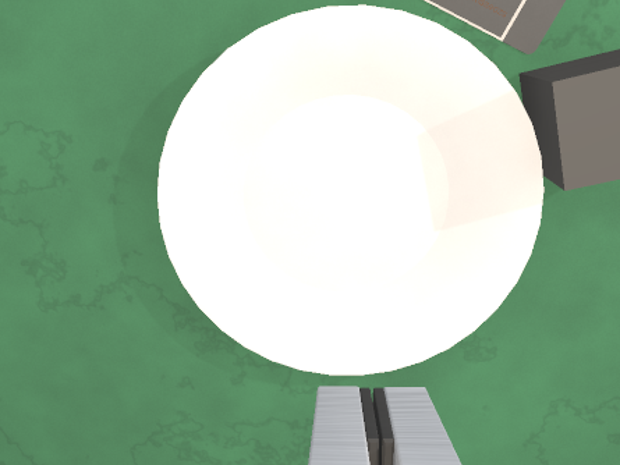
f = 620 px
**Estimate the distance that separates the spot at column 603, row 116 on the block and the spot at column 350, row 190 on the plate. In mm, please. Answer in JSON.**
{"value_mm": 106}

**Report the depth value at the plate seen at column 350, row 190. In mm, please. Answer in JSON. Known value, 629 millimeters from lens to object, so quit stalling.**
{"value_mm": 629}

